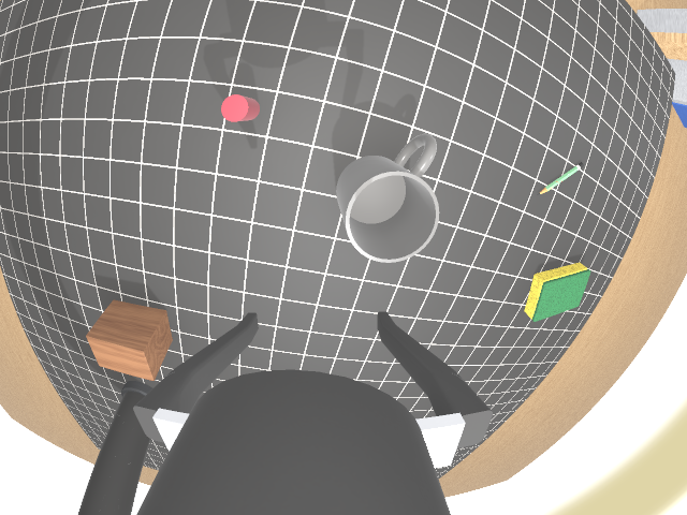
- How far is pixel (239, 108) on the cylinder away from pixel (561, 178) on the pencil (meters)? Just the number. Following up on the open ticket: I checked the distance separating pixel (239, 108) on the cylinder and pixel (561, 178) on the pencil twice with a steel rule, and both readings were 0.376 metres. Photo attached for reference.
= 0.376
